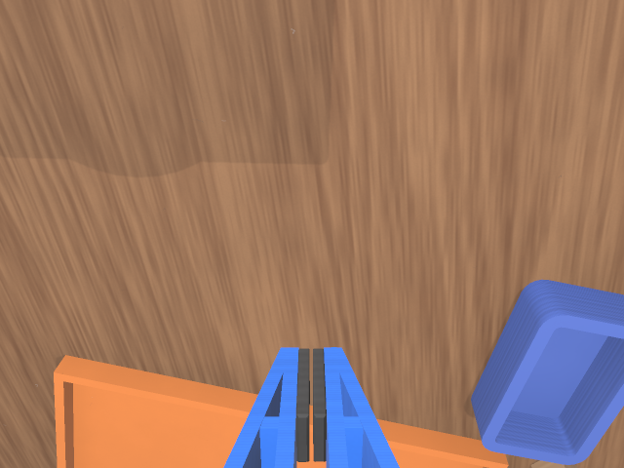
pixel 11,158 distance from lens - 9.9 inches.
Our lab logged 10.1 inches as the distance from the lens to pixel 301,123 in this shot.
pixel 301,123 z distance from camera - 10.1 inches.
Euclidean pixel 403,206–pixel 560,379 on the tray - 6.2 inches.
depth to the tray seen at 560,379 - 12.7 inches.
